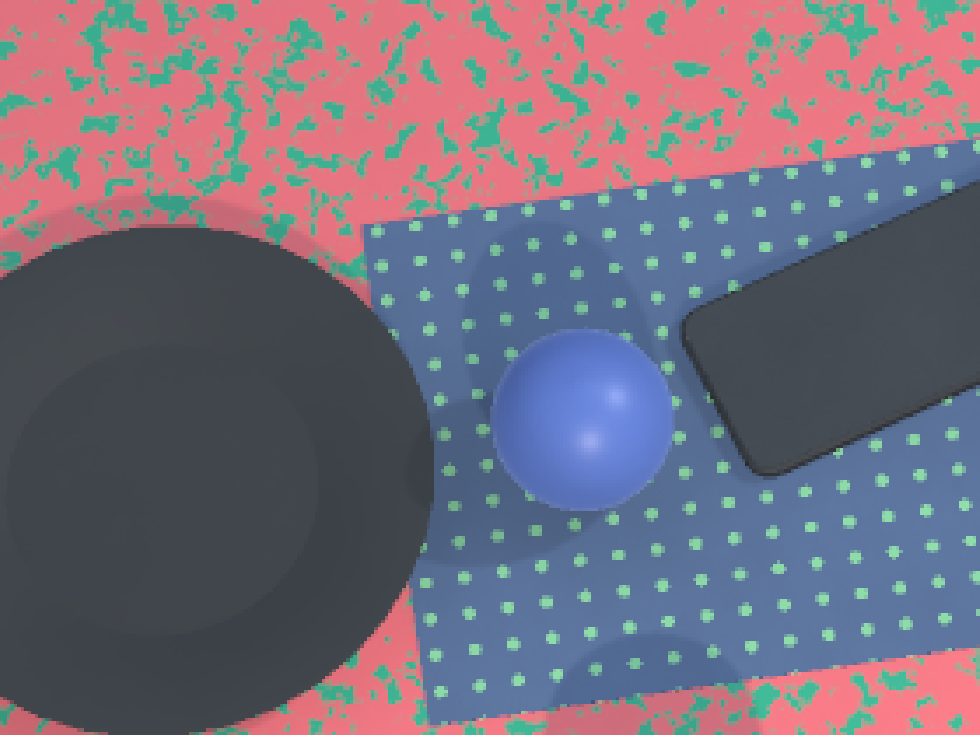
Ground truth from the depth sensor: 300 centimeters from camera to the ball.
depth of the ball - 300 centimeters
